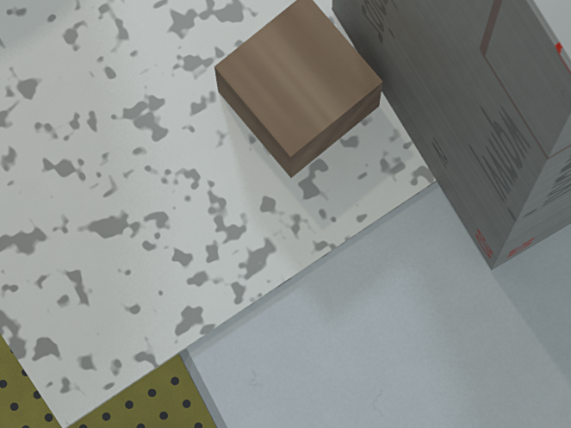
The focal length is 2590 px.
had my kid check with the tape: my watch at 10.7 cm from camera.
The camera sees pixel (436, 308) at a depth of 59.4 cm.
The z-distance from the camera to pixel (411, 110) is 57.4 cm.
